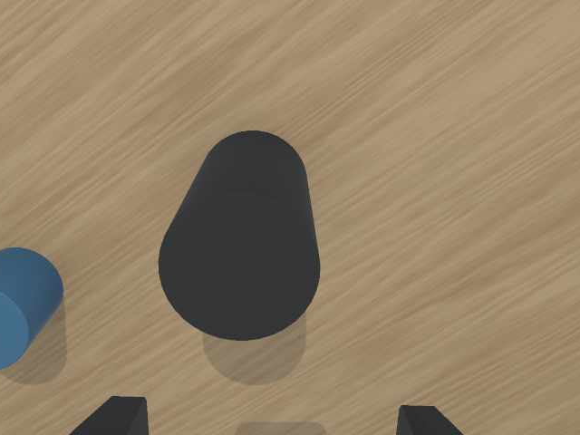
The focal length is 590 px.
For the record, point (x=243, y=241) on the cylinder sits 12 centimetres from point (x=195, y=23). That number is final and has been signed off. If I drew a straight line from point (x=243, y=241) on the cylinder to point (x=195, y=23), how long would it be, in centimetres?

12 centimetres

